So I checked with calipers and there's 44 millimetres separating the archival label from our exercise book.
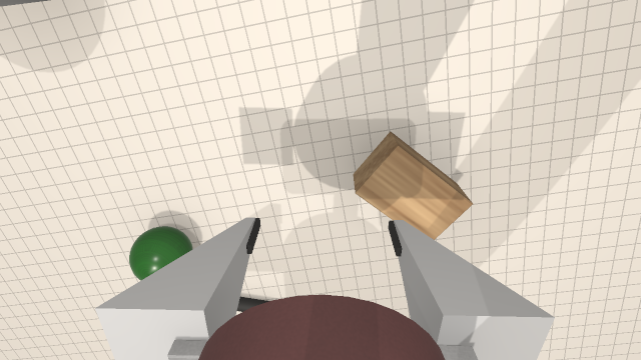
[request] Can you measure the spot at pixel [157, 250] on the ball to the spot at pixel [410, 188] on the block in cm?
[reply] About 16 centimeters apart.
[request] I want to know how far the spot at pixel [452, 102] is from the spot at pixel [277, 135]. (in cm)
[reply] They're about 10.8 centimeters apart.
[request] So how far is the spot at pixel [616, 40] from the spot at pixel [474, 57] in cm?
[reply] Roughly 7.5 centimeters in a straight line.
